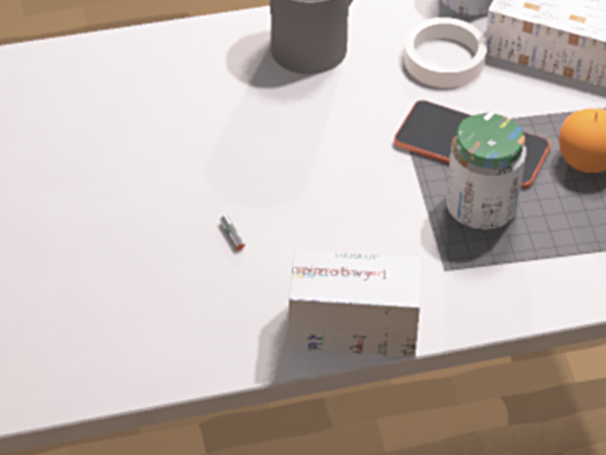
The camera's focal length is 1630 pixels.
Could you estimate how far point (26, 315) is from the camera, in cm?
roughly 163 cm
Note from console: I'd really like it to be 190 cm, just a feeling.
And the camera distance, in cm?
roughly 163 cm
